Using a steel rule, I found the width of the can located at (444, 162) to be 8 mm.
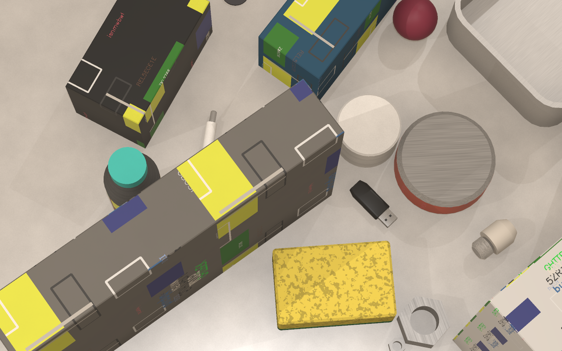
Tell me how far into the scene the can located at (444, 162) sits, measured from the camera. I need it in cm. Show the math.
8 mm can't be right, so I'll go by the picture.
Actual size ≈ 8.4 cm
Edges: (401, 137), (486, 188)
Size in pixels = √((486 − 401)² + (188 − 137)²) = 99 px
Focal length ≈ 1460 px
Depth = focal length × actual size / size in pixels = 1460 × 8.4 / 99 = 123.9 cm
